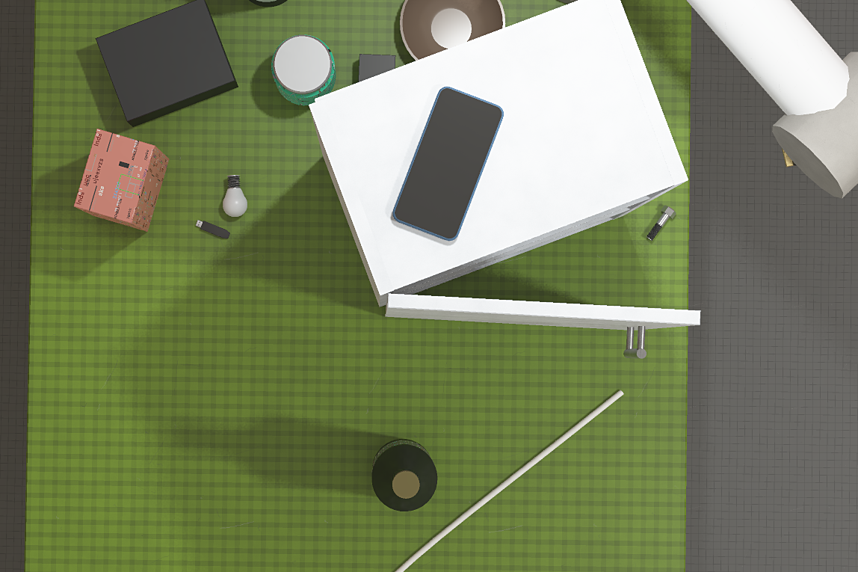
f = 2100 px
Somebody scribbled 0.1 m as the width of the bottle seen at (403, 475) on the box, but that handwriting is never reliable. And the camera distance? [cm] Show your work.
True span ≈ 7.4 cm
Endpoints: (371, 475), (436, 475)
Span in pixels = 436 - 371 = 65 px
Distance = focal length × true span / span in pixels = 2100 × 7.4 / 65 = 239.1 cm
